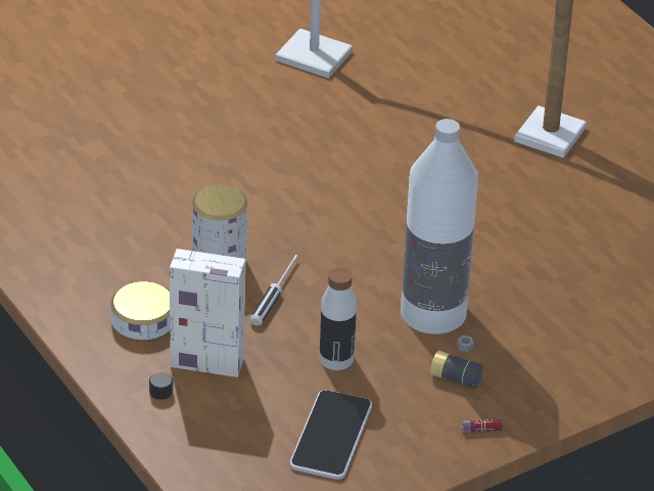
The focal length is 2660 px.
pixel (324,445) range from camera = 10.9 ft.
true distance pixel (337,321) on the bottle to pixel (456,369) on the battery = 0.5 ft.
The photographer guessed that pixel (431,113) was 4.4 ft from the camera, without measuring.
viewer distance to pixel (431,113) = 12.7 ft.
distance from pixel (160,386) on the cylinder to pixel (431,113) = 2.4 ft.
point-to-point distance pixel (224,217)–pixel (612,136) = 2.2 ft.
